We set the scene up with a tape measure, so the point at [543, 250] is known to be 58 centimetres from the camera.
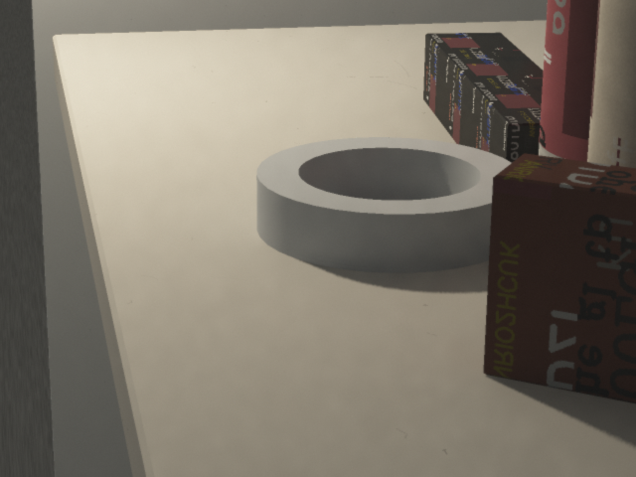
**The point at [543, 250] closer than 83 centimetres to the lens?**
Yes.

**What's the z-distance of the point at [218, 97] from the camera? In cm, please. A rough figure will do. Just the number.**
102

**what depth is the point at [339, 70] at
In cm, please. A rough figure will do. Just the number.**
110

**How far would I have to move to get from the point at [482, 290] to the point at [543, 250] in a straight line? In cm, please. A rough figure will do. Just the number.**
11

